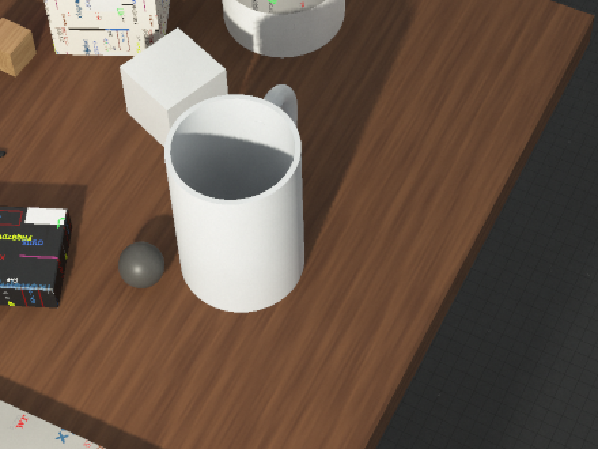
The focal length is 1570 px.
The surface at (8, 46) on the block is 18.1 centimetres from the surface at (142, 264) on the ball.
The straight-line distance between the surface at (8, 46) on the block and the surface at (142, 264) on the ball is 18.1 centimetres.
